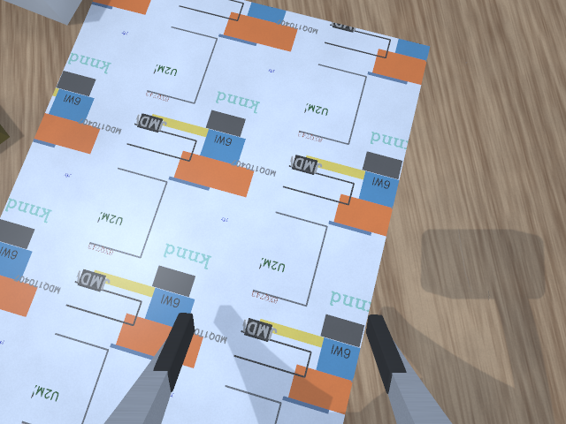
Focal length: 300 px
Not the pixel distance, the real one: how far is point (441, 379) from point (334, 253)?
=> The direct distance between point (441, 379) and point (334, 253) works out to 84 millimetres.
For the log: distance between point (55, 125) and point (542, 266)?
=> Taking depth into account, point (55, 125) and point (542, 266) are 287 millimetres apart.
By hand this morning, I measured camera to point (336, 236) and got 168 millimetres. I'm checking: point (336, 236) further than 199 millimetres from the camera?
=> No.
